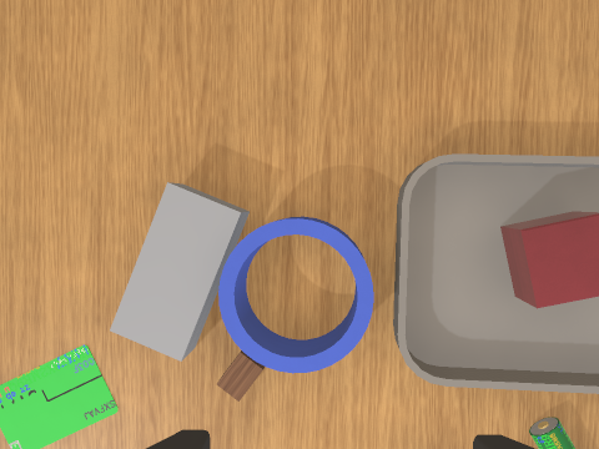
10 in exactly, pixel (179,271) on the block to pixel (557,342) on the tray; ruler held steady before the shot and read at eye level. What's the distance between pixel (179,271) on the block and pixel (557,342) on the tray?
10 in
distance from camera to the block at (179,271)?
15 in
